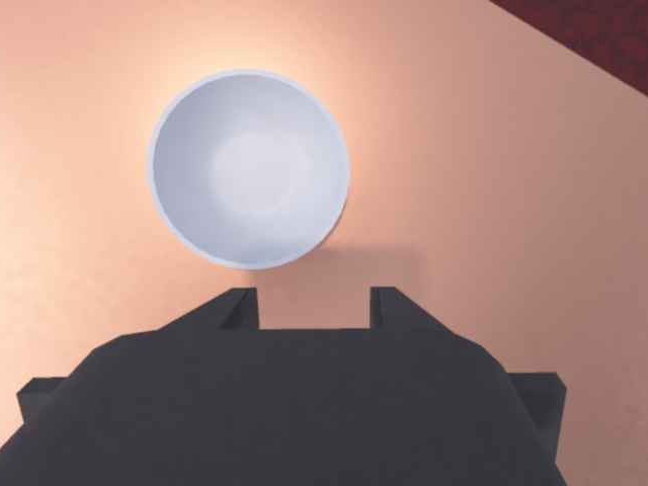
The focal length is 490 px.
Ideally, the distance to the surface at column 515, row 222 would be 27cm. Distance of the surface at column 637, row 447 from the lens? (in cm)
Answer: 32.3 cm.
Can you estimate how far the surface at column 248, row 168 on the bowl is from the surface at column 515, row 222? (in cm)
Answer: 16.7 cm.
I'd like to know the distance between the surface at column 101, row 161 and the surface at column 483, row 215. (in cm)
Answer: 22.3 cm.
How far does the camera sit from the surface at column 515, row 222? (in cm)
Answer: 29.8 cm.
